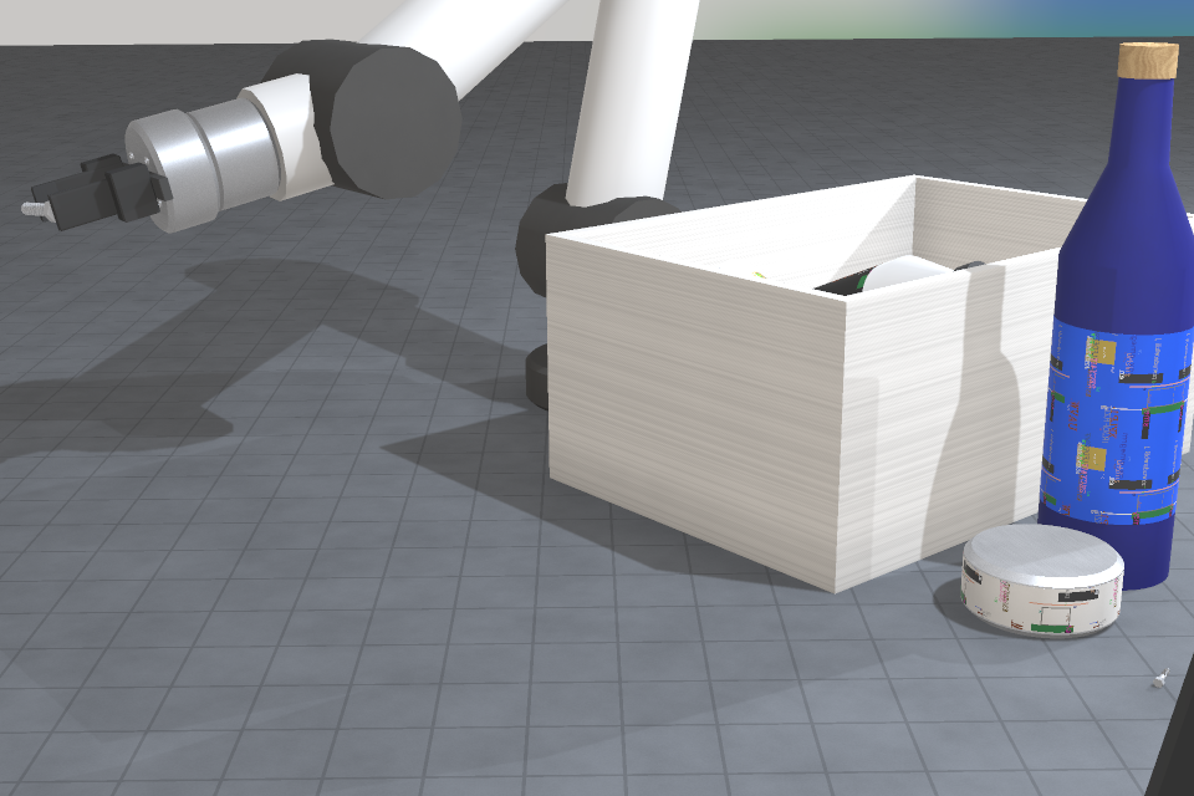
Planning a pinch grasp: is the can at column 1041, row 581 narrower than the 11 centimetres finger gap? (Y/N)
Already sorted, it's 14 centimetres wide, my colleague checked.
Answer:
N
